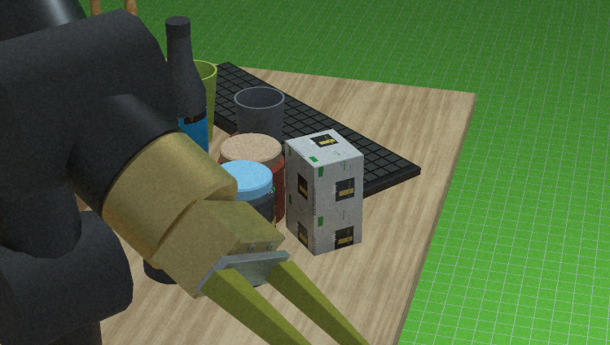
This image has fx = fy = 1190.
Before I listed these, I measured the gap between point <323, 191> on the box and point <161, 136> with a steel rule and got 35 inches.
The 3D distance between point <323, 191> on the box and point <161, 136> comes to 35 inches.
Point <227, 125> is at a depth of 87.1 inches.
